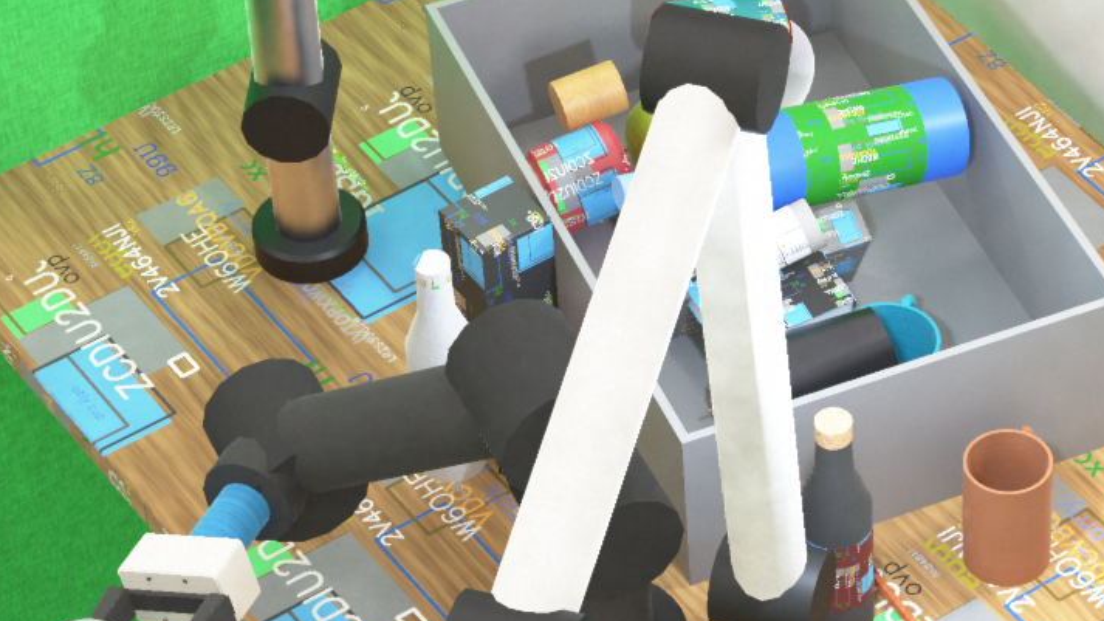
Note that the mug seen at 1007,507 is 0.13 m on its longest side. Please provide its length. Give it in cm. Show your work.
Actual size ≈ 13.0 cm (given)
Answer: 13.0 cm
